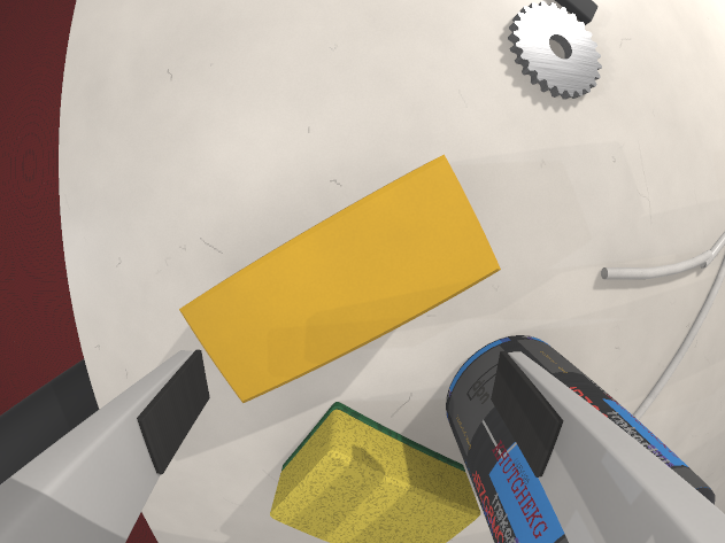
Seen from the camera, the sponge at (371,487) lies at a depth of 5.2 inches.
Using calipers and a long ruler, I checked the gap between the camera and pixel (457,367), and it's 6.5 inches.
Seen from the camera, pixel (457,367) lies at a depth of 6.5 inches.
